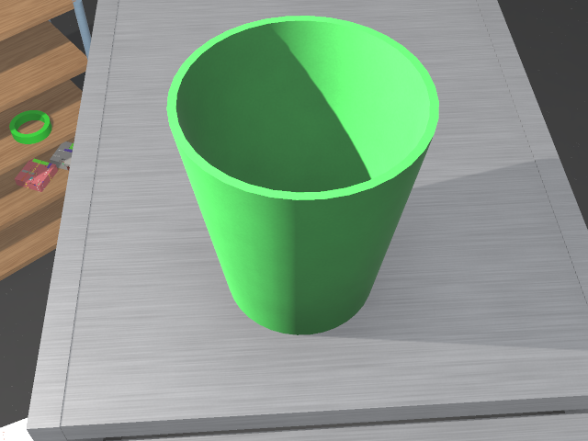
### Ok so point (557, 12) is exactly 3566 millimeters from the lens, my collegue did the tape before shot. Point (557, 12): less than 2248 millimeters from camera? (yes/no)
no

